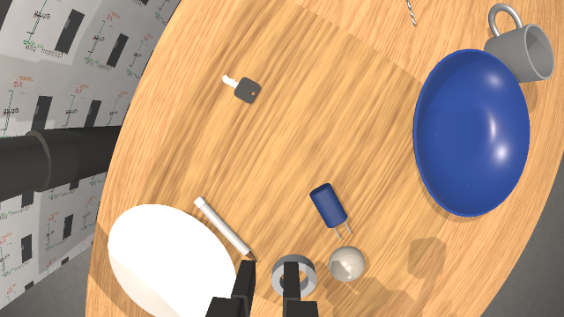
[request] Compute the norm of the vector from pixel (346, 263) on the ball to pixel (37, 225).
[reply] 26.2 inches
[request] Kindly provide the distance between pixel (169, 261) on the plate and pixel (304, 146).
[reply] 8.3 inches
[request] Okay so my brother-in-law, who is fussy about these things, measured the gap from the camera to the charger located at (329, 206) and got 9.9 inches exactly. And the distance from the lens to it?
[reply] 9.9 inches
